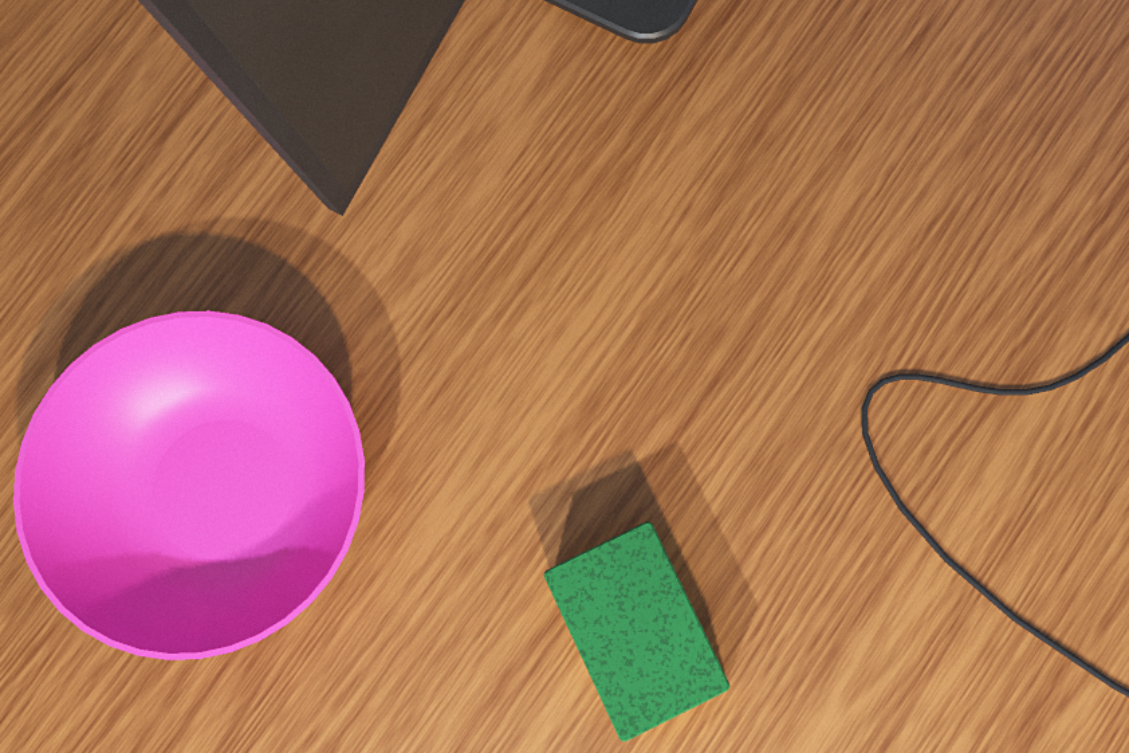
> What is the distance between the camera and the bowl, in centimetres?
The camera is 61 centimeters from the bowl.
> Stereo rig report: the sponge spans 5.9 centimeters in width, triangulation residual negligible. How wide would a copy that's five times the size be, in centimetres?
Going by the figure you gave, it's 29.5 centimeters.
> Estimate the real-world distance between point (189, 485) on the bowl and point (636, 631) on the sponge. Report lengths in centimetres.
Straight line: 25.2 centimeters.
